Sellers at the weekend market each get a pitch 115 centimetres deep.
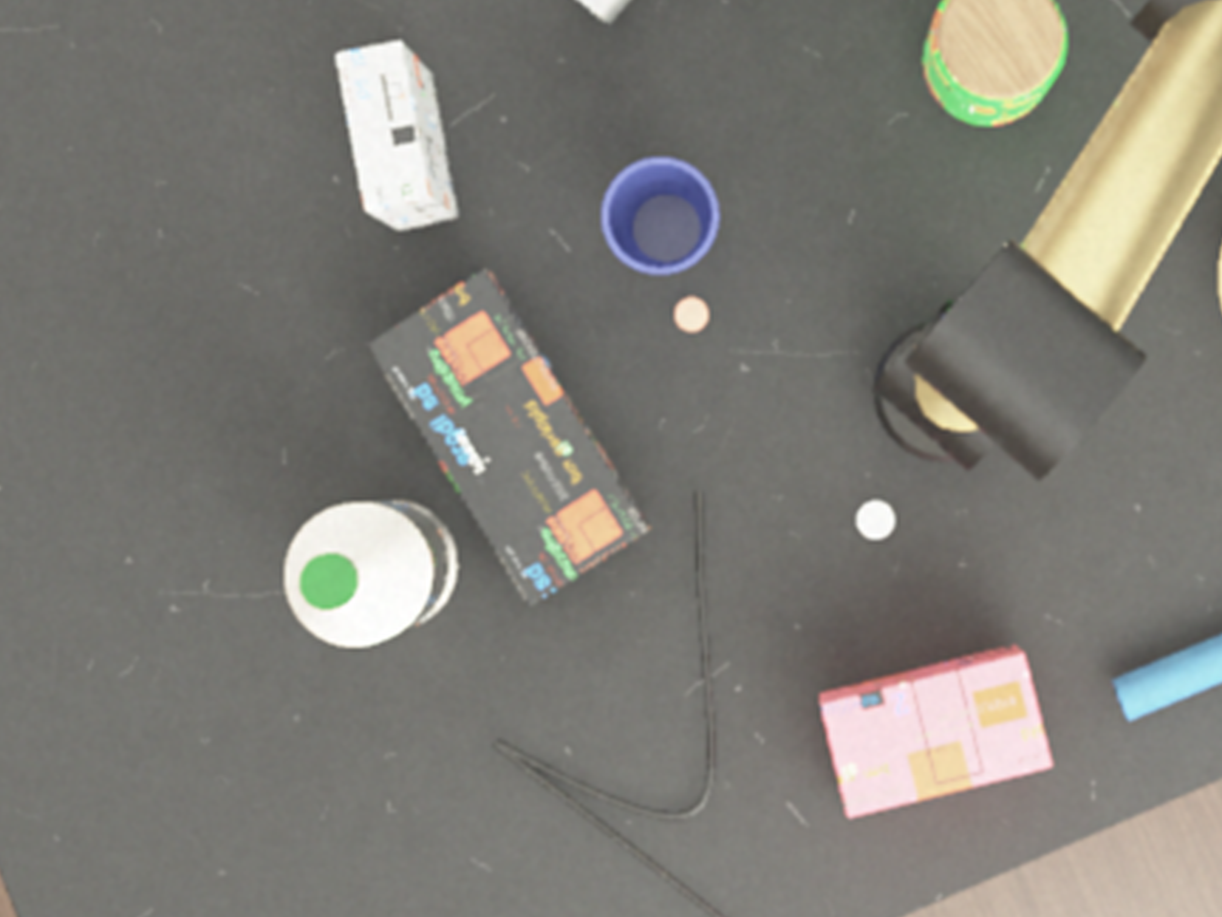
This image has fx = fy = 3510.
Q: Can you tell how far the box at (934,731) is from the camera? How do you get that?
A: Actual size: about 11.8 cm
Edge pixels: (836, 755), (1036, 705)
Size in pixels = sqrt((1036 - 836)^2 + (755 - 705)^2) = 206 px
Depth = focal length * actual size / size in pixels = 3510 * 11.8 / 206 = 201.1 cm
